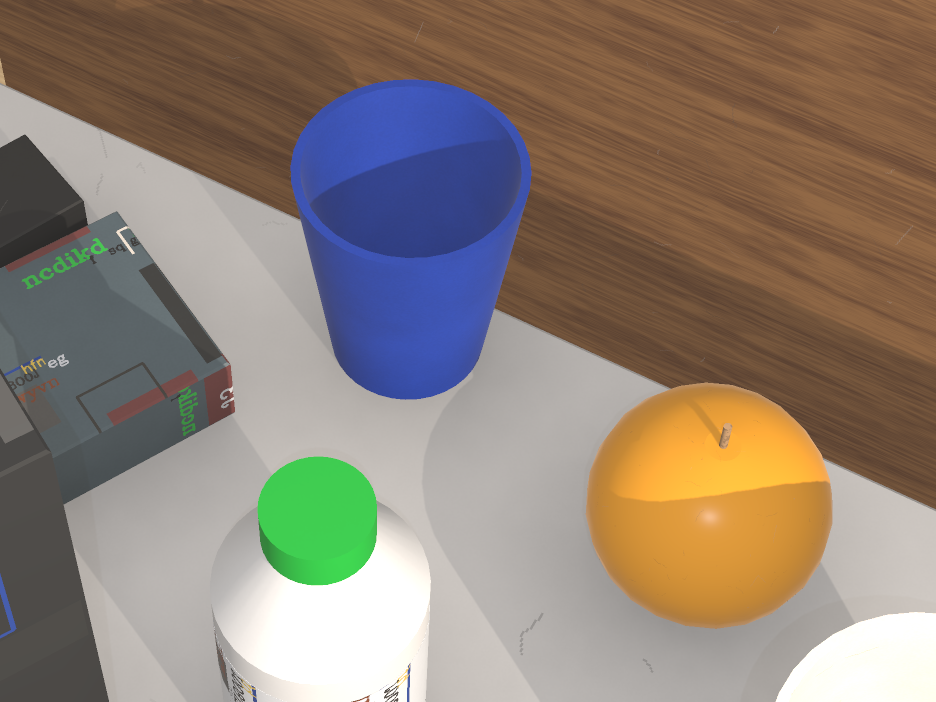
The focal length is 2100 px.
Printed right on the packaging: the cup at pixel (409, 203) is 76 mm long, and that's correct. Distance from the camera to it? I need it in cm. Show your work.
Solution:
Actual span = 7.6 cm (as stated)
Edges: (387, 81), (463, 379)
Span in the image = √((463 - 387)² + (379 - 81)²) = 308 px
Depth = focal length · actual span / span in the image = 2100 · 7.6 / 308 = 51.8 cm
